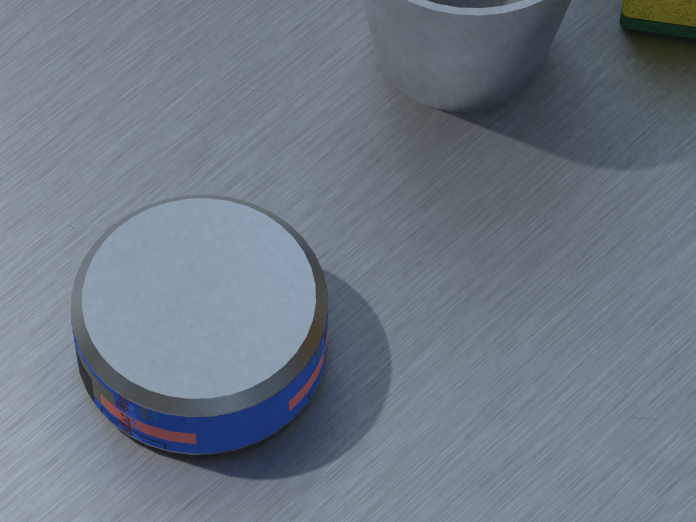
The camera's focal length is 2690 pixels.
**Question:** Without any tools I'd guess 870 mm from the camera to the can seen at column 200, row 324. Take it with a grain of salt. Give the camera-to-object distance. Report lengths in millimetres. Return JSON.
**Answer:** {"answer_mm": 878}

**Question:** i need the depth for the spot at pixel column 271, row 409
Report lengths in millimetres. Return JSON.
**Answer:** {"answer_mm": 876}

